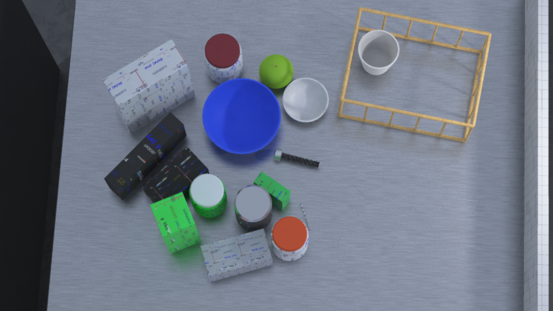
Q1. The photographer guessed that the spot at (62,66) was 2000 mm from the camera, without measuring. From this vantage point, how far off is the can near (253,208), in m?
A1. 2.56

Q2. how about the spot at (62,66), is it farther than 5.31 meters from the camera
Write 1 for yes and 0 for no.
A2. 0

